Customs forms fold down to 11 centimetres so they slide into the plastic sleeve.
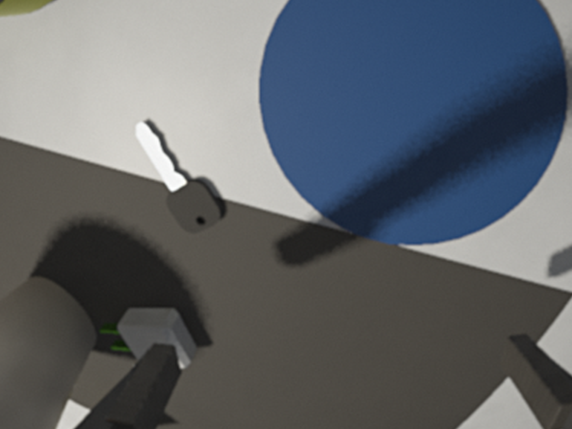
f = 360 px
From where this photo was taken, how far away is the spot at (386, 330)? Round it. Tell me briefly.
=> The range from the camera to the spot at (386, 330) is 15 centimetres.
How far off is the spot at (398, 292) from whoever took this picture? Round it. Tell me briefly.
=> Relative to the camera, the spot at (398, 292) sits at a depth of 14 centimetres.
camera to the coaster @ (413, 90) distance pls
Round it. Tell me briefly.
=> The distance between the lens and the coaster @ (413, 90) is 10 centimetres.
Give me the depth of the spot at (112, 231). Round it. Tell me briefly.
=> The z-distance from the camera to the spot at (112, 231) is 15 centimetres.
